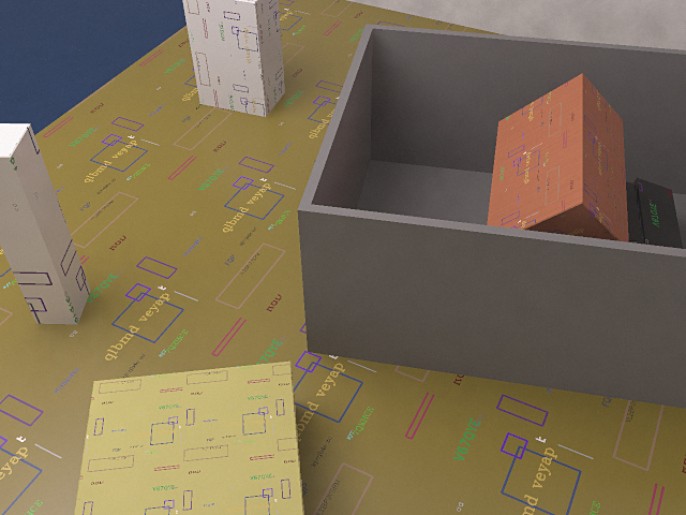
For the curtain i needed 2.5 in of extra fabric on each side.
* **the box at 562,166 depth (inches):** 24
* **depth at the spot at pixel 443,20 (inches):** 44
